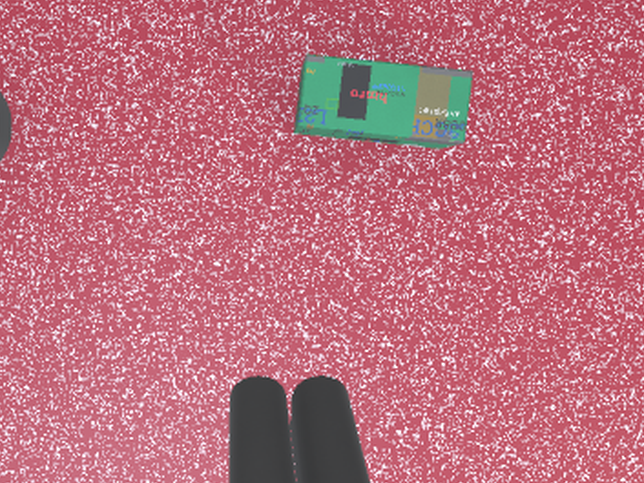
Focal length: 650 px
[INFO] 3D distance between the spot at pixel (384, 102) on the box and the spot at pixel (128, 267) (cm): 15.6
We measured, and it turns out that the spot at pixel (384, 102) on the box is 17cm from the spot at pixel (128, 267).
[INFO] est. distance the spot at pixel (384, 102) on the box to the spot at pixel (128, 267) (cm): 17
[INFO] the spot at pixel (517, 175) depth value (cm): 38.1
